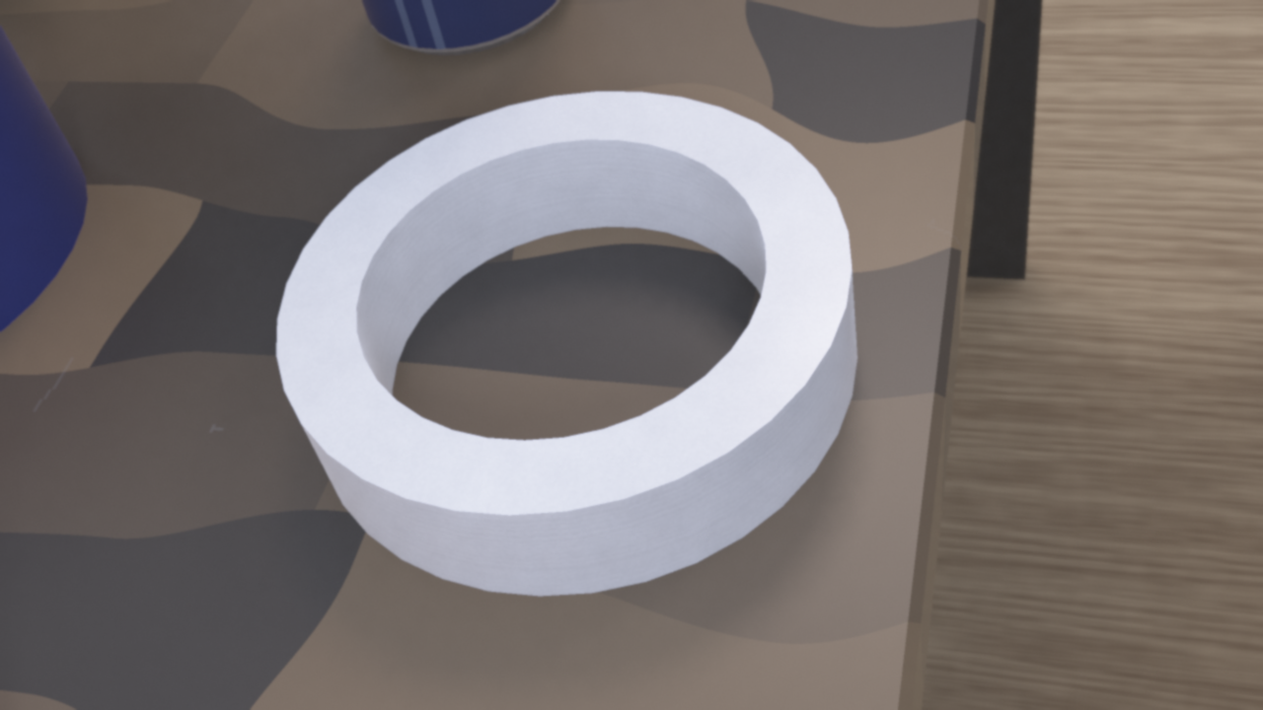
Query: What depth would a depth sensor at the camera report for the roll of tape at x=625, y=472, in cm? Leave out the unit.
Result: 23.5
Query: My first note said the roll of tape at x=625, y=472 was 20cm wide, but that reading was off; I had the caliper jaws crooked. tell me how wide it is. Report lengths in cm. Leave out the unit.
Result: 10
